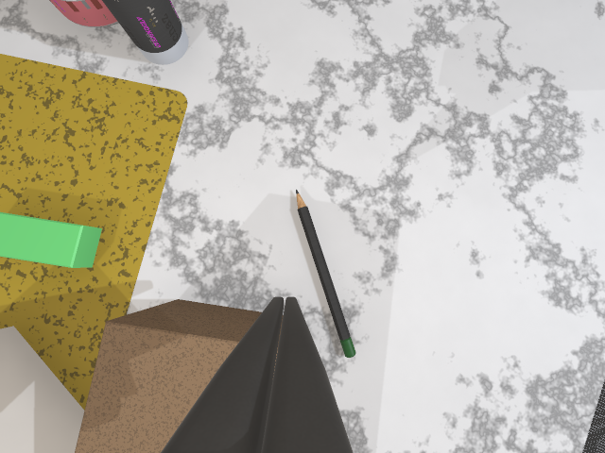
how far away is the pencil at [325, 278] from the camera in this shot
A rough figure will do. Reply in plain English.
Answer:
Its depth is about 23 centimeters.
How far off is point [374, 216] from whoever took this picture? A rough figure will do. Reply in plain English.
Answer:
The camera is 24 centimeters from point [374, 216].
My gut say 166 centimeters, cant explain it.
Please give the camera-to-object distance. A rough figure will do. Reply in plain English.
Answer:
It's 24 centimeters away.
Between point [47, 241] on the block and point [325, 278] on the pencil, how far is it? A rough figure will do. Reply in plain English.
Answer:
About 22 centimeters, straight-line.
